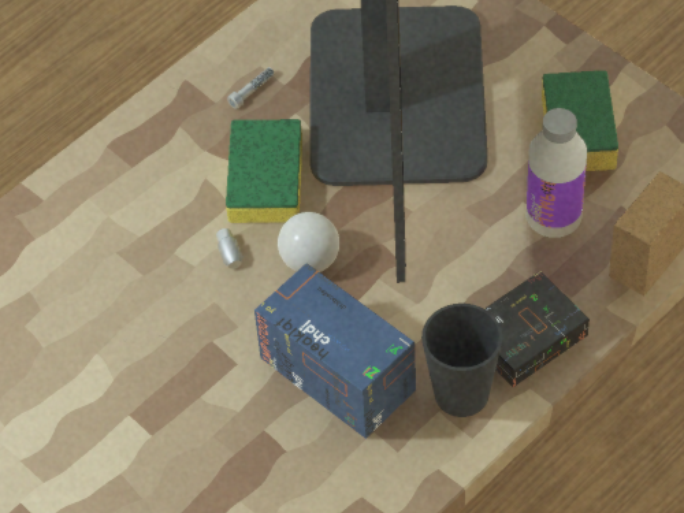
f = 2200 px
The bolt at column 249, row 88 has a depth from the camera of 2.15 metres.
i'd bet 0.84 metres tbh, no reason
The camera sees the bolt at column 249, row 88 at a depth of 2.15 metres.
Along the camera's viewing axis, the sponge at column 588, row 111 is 2.09 metres out.
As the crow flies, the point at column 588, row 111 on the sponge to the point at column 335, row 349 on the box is 0.38 metres.
